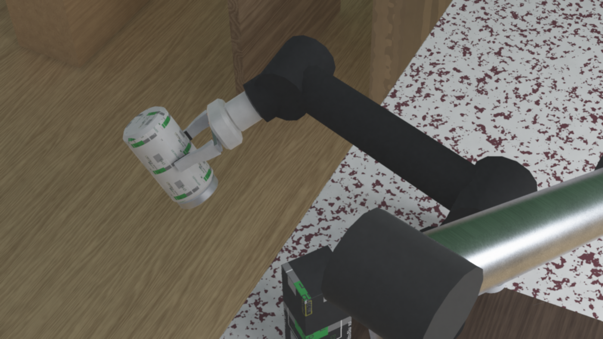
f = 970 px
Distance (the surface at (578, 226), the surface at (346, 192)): 78.2 cm
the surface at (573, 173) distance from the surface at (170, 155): 67.9 cm
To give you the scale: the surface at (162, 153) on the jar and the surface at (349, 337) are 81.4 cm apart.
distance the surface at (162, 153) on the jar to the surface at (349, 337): 81.4 cm
